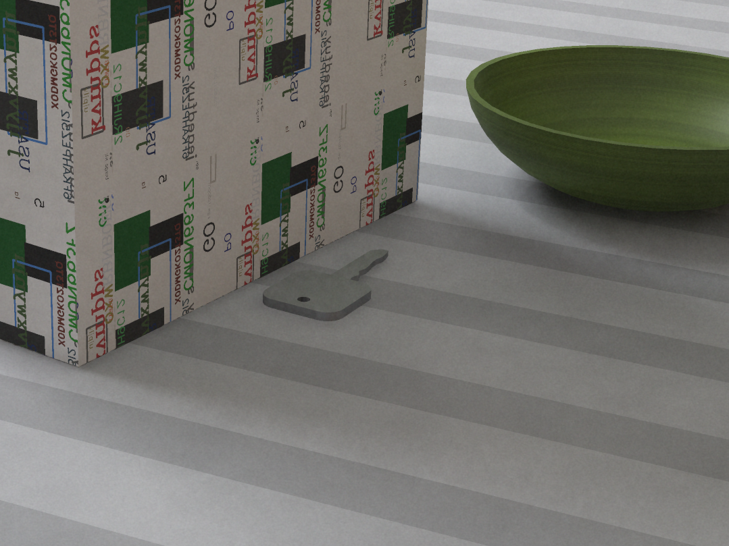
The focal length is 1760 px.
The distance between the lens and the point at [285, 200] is 561 millimetres.
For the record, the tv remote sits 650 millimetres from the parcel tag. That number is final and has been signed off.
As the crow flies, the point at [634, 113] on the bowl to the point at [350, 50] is 172 millimetres.
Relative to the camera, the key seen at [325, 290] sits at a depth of 546 millimetres.
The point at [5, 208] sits 490 millimetres from the camera.
